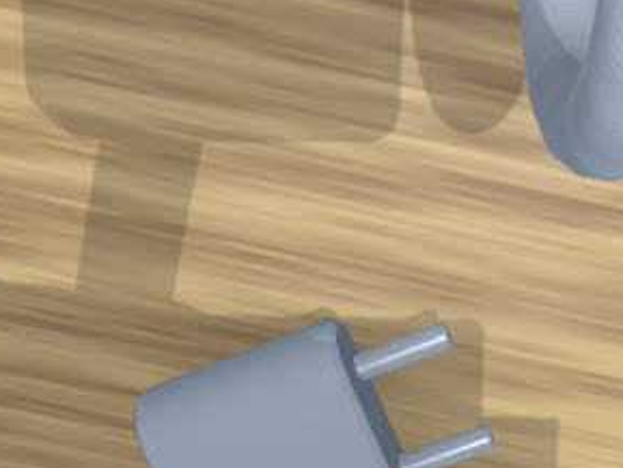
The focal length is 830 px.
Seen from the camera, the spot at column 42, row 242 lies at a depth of 14.6 centimeters.
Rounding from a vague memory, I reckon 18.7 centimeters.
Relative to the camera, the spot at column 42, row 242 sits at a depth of 14.6 centimeters.
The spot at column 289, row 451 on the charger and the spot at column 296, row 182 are 4.3 centimeters apart.
